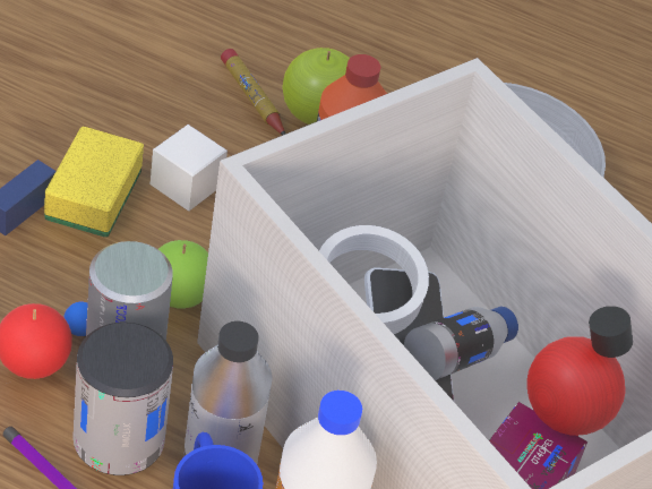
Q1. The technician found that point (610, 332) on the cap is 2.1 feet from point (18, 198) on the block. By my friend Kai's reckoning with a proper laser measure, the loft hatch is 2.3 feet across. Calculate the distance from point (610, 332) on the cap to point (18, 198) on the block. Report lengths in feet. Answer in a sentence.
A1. The direct distance between point (610, 332) on the cap and point (18, 198) on the block works out to 2.1 feet.

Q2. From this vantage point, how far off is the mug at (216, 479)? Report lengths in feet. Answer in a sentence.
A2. The camera depth at the mug at (216, 479) is 5.2 feet.

